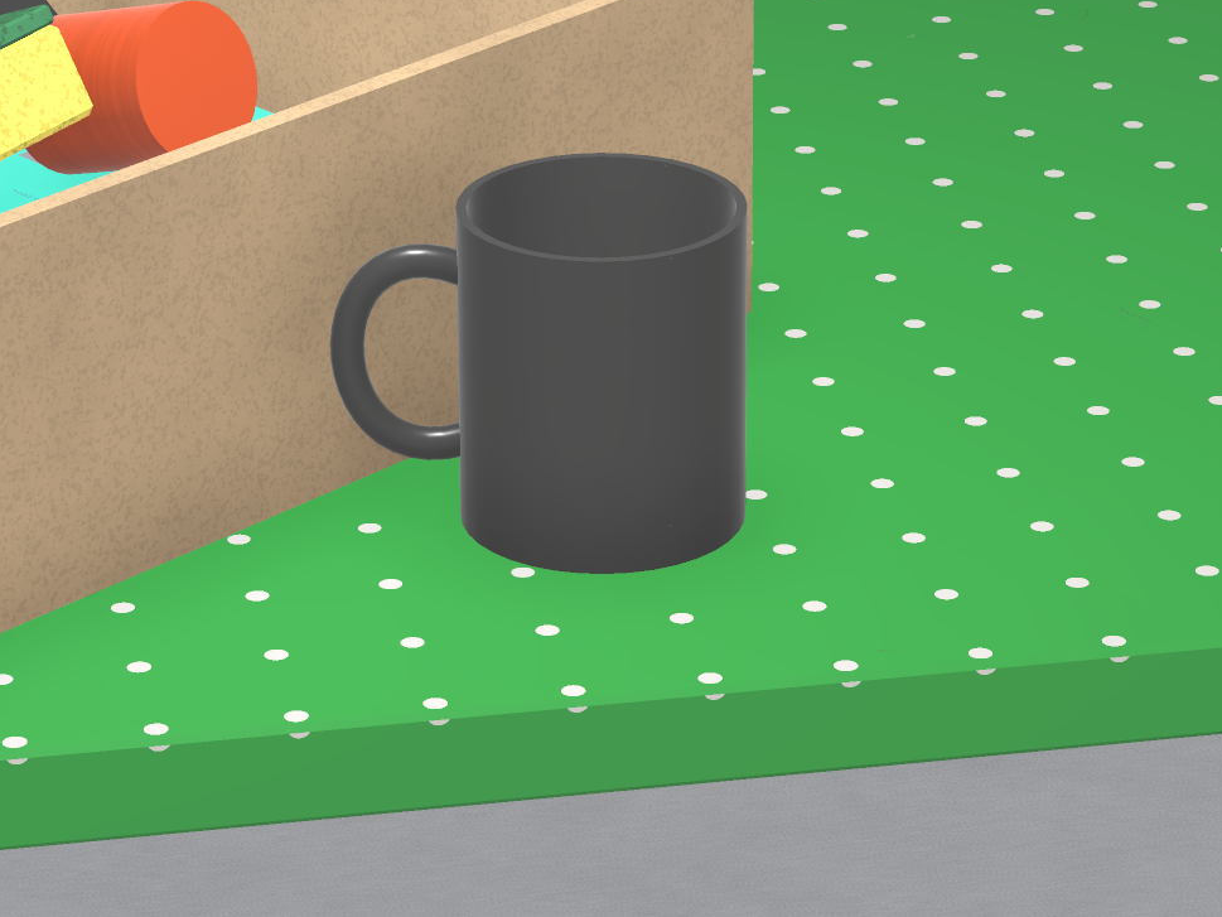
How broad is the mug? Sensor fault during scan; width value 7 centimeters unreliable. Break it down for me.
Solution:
Distance ≈ 164.3 cm
Edge pixels: (330, 361), (745, 364)
Span in pixels = sqrt((745 - 330)^2 + (364 - 361)^2) = 415 px
Focal length ≈ 5750 px
Actual span = distance * span in pixels / focal length = 164.3 * 415 / 5750 = 11.9 cm
